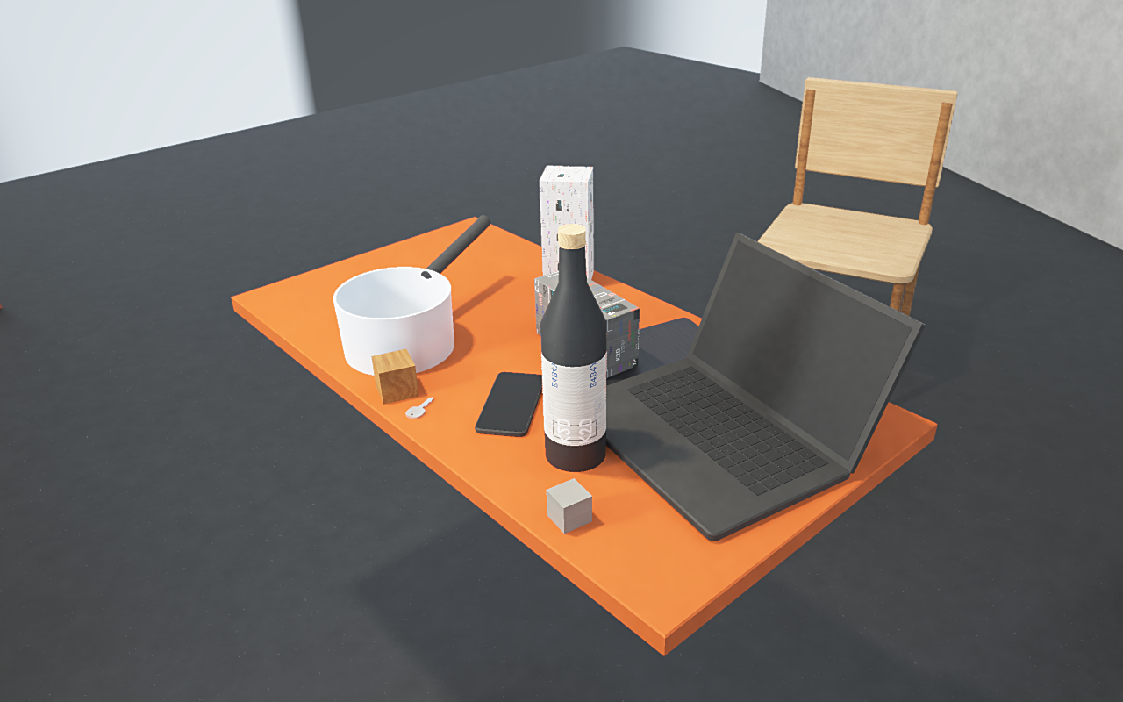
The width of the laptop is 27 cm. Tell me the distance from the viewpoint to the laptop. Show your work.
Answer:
Actual size ≈ 27.0 cm (your figure)
Edges: (668, 502), (849, 288)
Size in pixels = √((849 - 668)² + (502 - 288)²) = 280 px
Focal length ≈ 870 px
Depth = focal length · actual size / size in pixels = 870 · 27.0 / 280 = 83.9 cm
